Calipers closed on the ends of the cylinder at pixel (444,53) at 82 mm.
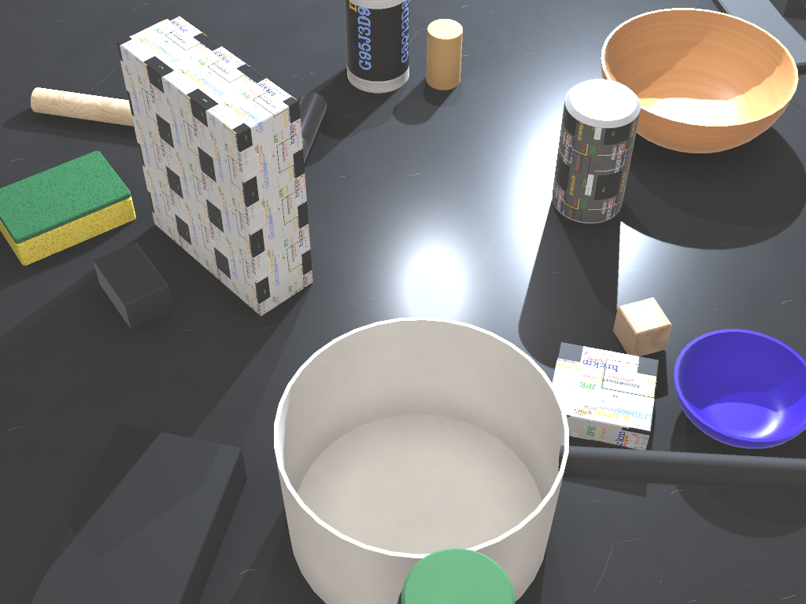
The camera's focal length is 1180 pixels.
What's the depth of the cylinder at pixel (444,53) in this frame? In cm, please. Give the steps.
Real span ≈ 8.2 cm (from the question)
Edges: (442, 90), (445, 19)
Apparent span = √((445 − 442)² + (90 − 19)²) = 71 px
Depth = focal length × real span / apparent span = 1180 × 8.2 / 71 = 136.3 cm
